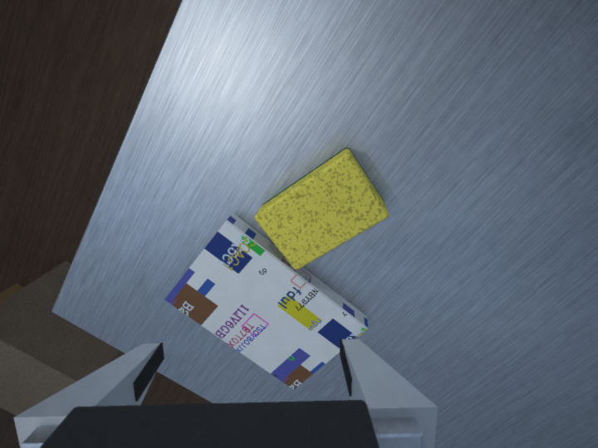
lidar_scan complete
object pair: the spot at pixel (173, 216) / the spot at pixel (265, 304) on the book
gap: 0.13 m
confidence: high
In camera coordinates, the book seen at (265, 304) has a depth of 0.346 m.
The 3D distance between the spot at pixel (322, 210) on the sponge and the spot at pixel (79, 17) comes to 1.304 m.
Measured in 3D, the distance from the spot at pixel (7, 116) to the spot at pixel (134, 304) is 1.367 m.
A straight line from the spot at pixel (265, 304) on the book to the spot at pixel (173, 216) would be 0.13 m long.
